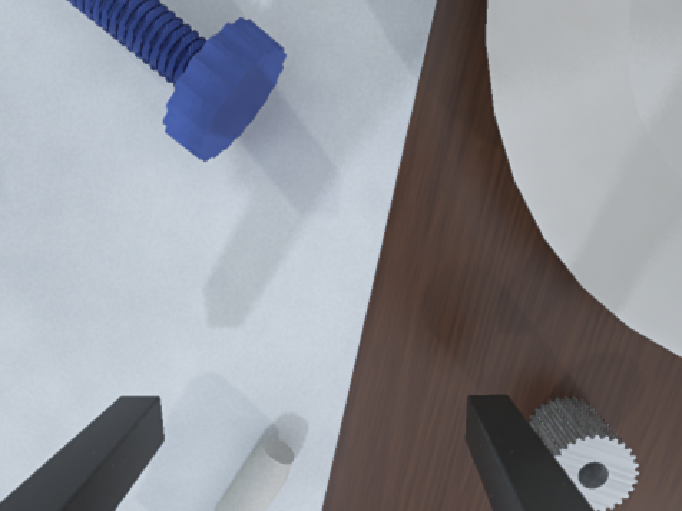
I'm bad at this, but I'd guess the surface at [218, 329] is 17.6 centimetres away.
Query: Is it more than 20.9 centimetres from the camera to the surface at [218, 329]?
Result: no
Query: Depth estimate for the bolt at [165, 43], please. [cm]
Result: Somewhere near 10.3 centimetres.
